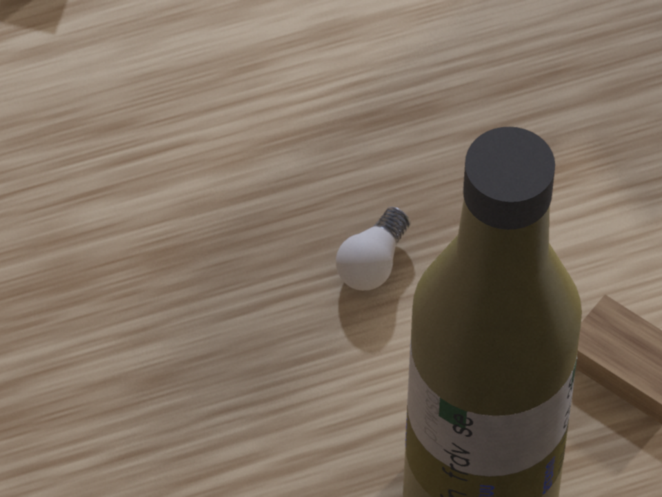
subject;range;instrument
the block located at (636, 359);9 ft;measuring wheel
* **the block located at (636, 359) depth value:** 9 ft
